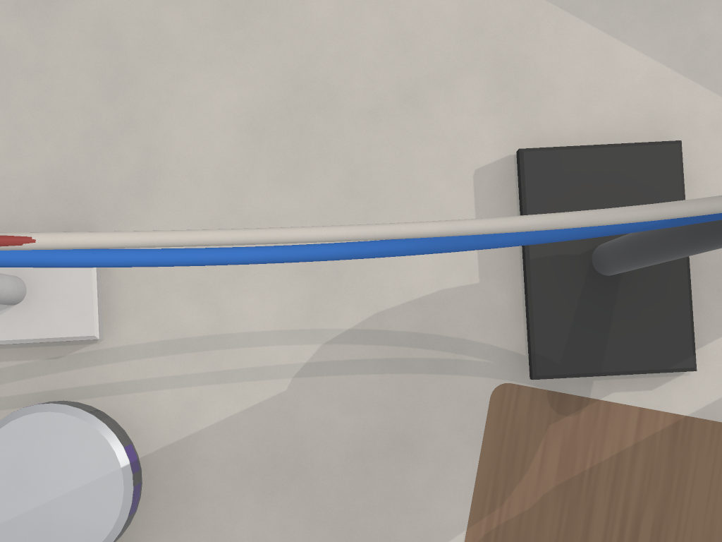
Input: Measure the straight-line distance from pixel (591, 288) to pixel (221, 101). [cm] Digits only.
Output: 22.1
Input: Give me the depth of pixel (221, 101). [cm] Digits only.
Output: 67.5
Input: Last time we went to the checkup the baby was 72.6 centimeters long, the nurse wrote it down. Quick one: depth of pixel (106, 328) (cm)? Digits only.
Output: 66.9
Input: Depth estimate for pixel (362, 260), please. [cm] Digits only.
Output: 67.1
